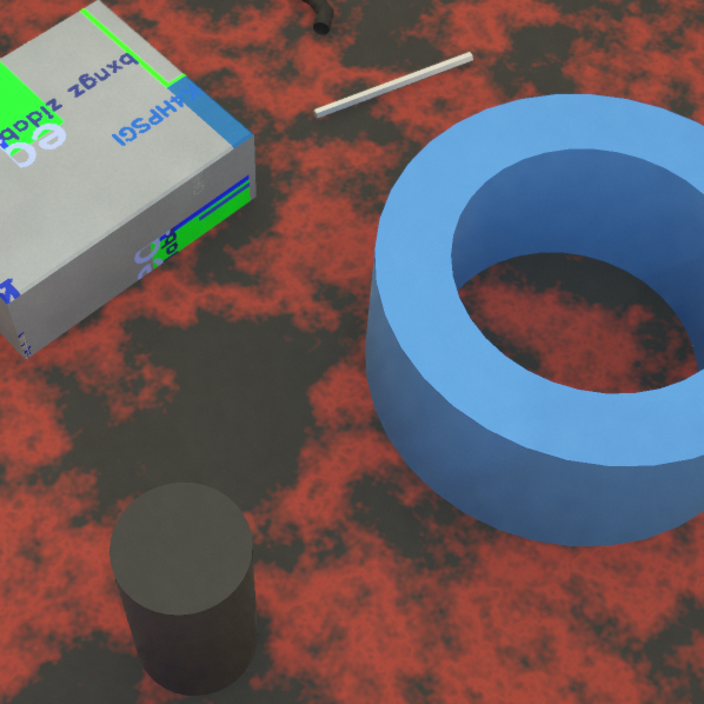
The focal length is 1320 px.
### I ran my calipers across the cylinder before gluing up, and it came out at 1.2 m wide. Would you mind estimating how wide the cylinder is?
That 1.2 m doesn't fit this picture. I'd estimate 1.2 inches.

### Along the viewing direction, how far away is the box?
Approximately 14.6 inches.

